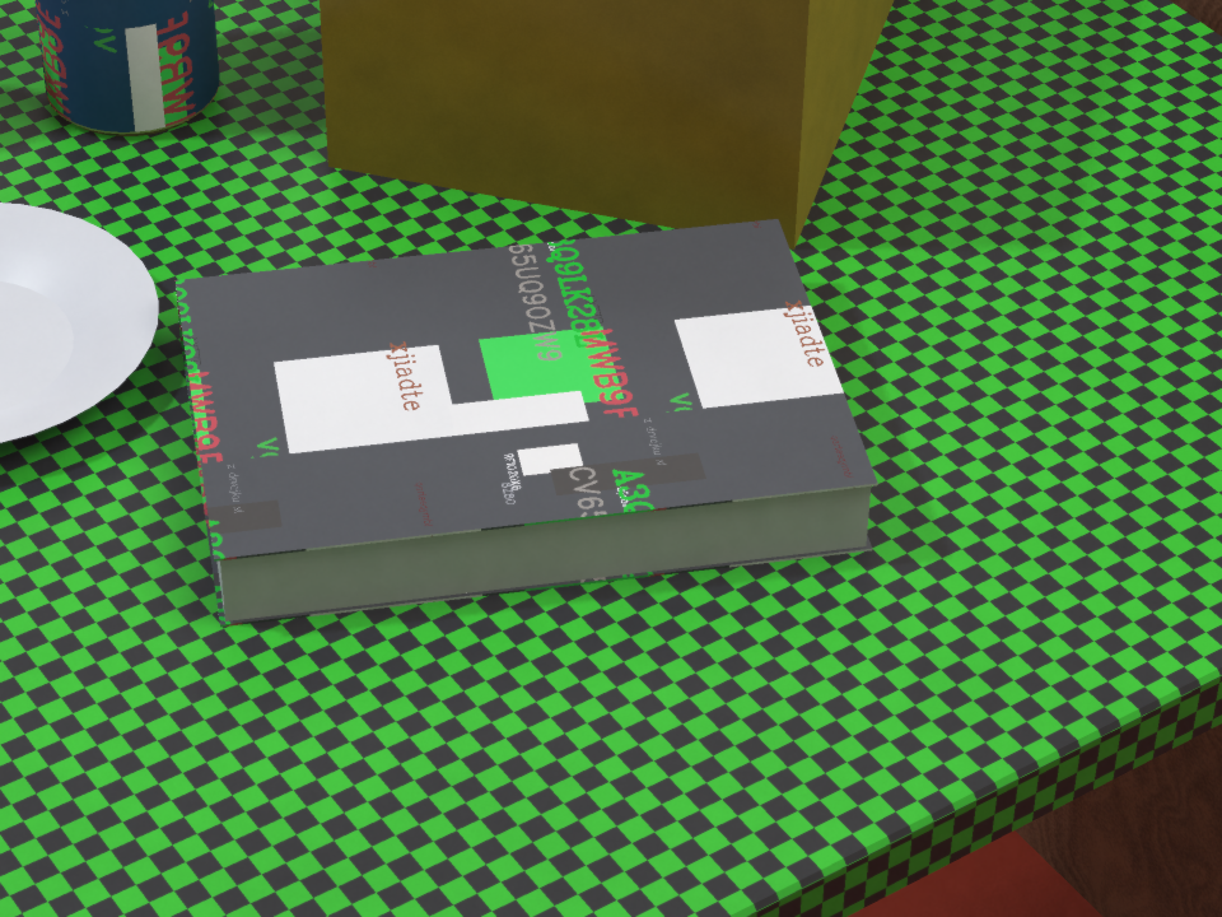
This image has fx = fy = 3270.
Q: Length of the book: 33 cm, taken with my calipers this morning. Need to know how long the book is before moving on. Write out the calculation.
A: True size = 33.0 cm, as given
There's nothing to calculate: the length is 33.0 cm.
